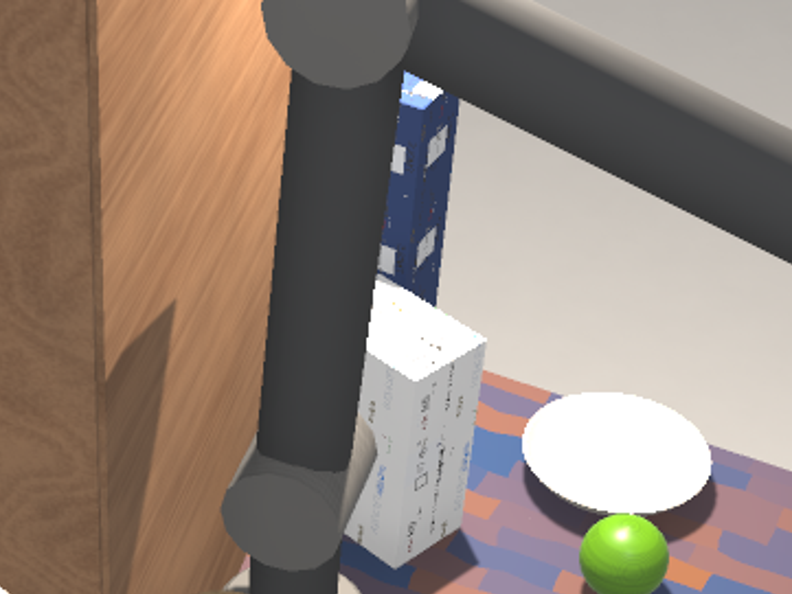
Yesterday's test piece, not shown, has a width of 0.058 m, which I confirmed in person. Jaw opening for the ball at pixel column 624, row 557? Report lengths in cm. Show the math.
Depth ≈ 128.4 cm
Edge pixels: (593, 527), (655, 589)
Span in the image = √((655 - 593)² + (589 - 527)²) = 88 px
Focal length ≈ 2020 px
Physical span = depth × span in the image / focal length = 128.4 × 88 / 2020 = 5.6 cm
